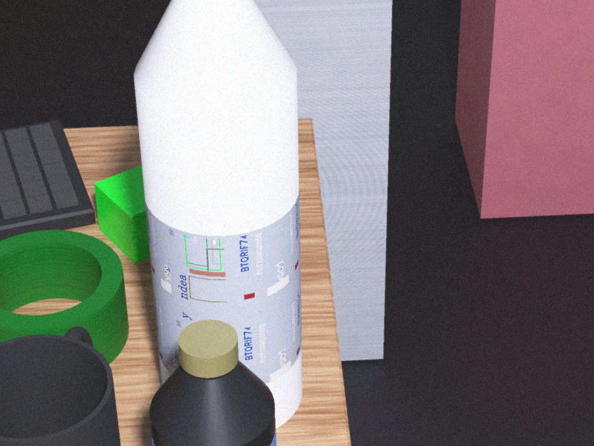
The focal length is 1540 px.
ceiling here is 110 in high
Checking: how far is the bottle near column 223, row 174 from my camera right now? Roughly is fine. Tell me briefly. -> The bottle near column 223, row 174 sits about 32 in away.
